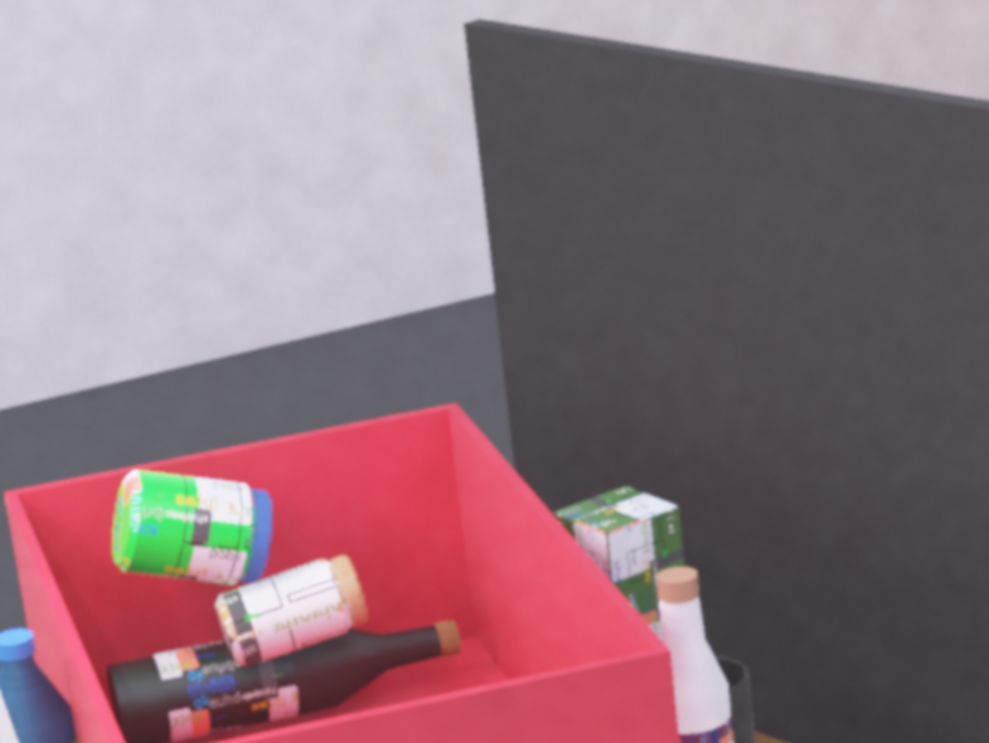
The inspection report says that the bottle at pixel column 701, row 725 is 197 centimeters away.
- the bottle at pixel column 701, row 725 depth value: 197 centimeters.
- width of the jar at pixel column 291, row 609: 5 centimeters.
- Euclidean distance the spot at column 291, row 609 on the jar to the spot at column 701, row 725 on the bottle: 34 centimeters.
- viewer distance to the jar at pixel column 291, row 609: 220 centimeters.
